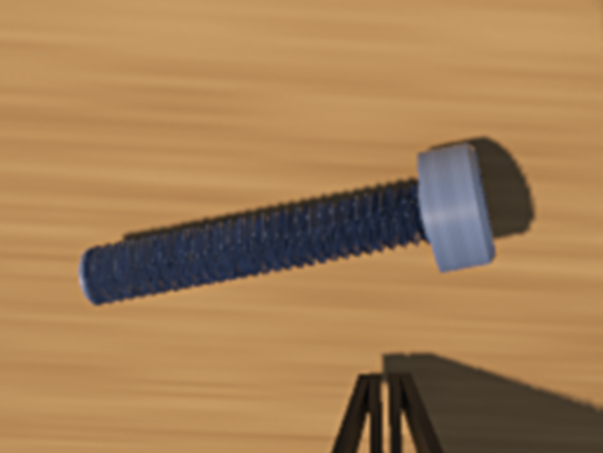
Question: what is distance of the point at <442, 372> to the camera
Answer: approximately 13.3cm

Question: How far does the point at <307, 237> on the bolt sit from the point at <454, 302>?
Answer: approximately 3cm

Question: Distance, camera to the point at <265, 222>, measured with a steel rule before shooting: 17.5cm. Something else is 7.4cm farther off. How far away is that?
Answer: 24.9cm

